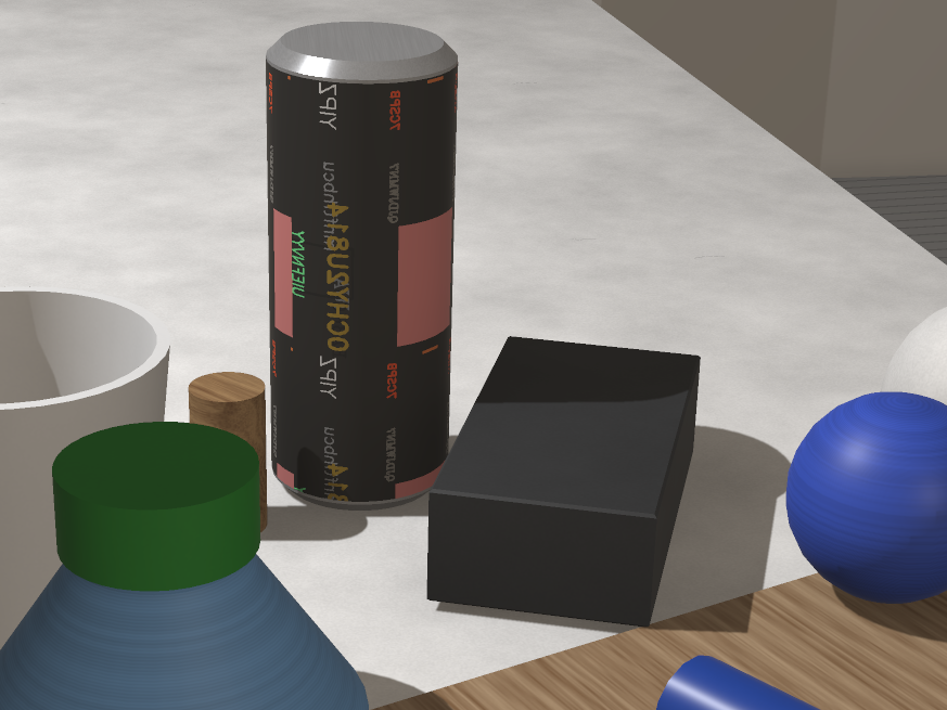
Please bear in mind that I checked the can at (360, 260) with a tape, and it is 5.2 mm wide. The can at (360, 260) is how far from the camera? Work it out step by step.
5.2 mm can't be right, so I'll go by the picture.
Physical size: about 5.2 cm
Edges: (269, 266), (452, 266)
Size in the image = 452 - 269 = 183 px
Focal length: about 2050 px
Depth = focal length * physical size / size in the image = 2050 * 5.2 / 183 = 58.3 cm
